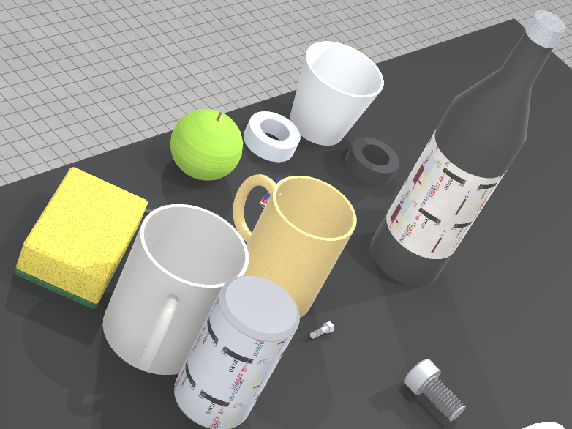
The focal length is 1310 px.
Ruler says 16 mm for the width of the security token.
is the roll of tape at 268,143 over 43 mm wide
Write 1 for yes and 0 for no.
1
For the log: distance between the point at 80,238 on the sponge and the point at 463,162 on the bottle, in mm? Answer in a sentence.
Going straight from the point at 80,238 on the sponge to the point at 463,162 on the bottle covers 345 mm.
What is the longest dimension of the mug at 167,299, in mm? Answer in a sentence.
The overall length of the mug at 167,299 works out to 140 mm.
